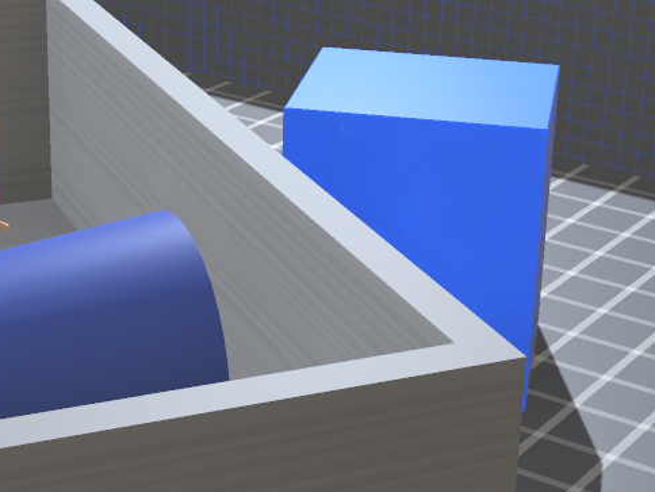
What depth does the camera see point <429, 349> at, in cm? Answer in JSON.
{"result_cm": 33.1}
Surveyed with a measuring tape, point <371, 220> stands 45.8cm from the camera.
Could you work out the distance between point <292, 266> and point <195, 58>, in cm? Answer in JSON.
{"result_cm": 50.4}
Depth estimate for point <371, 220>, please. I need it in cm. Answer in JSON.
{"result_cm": 45.8}
